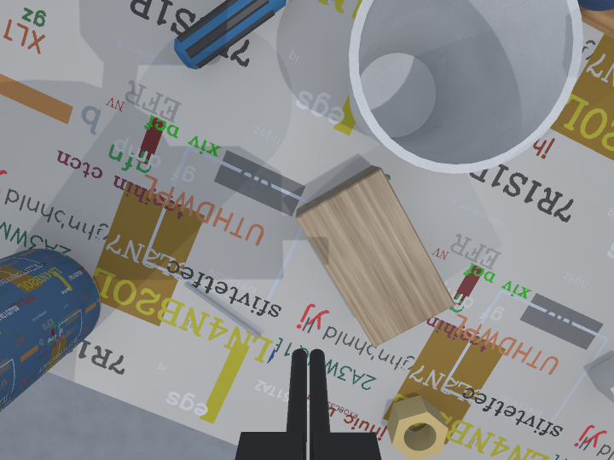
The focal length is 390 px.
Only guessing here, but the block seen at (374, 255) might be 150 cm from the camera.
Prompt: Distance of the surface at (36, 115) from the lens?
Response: 22.1 cm.

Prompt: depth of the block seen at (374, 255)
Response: 20.6 cm.

